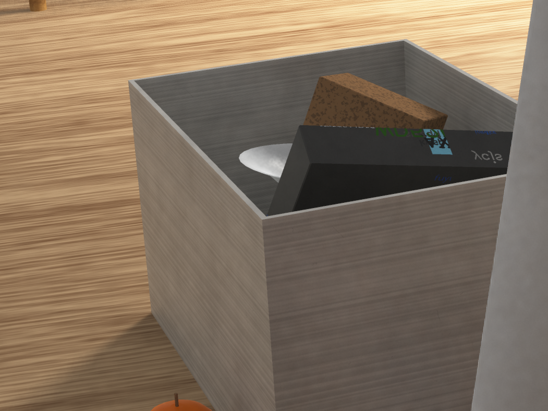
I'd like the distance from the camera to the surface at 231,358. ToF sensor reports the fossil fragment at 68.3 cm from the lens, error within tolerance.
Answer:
Looks like 117.7 cm.
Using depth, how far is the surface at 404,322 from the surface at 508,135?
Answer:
Roughly 18.2 cm in a straight line.
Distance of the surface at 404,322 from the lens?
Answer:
Estimated at 108.8 cm.
